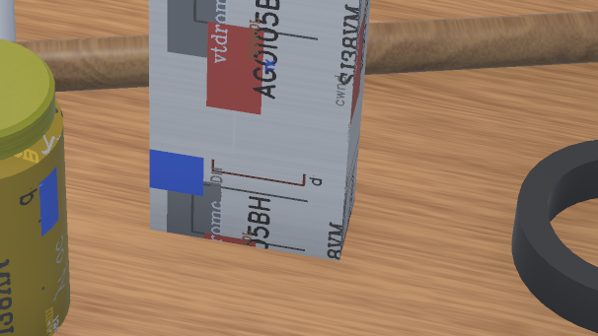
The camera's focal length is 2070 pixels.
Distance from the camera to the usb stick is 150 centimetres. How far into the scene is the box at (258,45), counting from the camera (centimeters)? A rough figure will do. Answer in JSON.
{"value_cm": 84}
